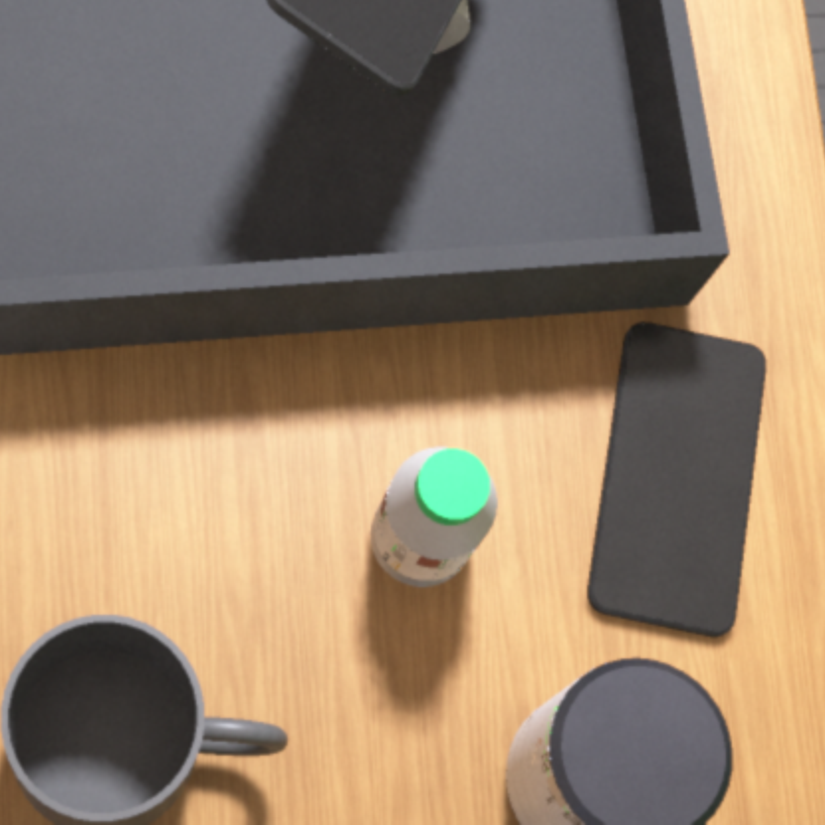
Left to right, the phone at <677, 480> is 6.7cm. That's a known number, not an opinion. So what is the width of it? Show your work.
Actual size = 6.7 cm (from the question)
No estimate is needed, so the answer is 6.7 cm.
